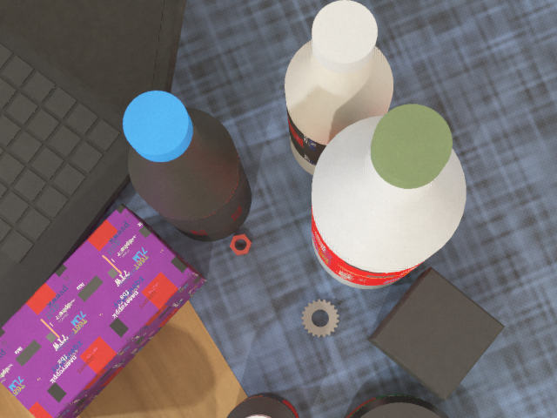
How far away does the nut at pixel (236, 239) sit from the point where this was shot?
Close to 0.665 metres.
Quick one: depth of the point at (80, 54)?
Around 0.642 metres.
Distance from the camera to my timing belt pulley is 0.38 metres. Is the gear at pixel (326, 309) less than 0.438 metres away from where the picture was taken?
No.
